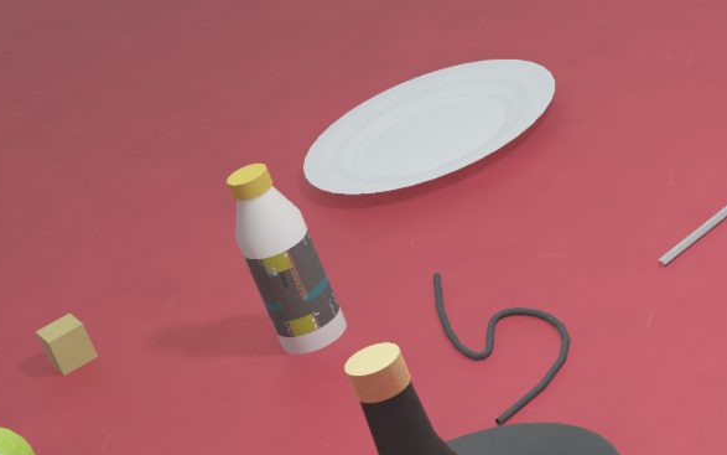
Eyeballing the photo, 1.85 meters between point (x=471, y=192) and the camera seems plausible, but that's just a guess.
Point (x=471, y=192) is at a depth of 2.04 meters.
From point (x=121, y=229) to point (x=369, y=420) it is 0.92 meters.
